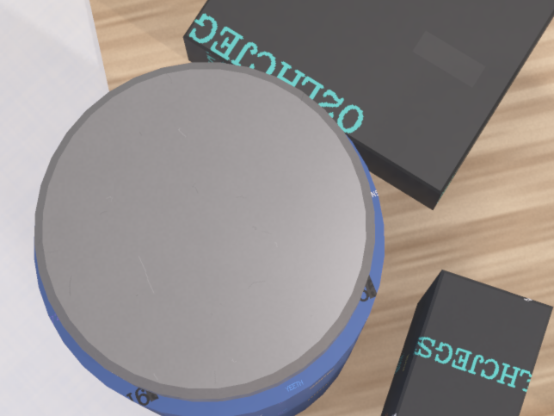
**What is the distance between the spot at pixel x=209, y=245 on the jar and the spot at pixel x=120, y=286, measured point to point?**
The straight-line distance between the spot at pixel x=209, y=245 on the jar and the spot at pixel x=120, y=286 is 2 cm.

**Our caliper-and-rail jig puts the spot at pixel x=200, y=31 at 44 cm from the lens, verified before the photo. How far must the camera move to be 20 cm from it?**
It works out to 24 cm.

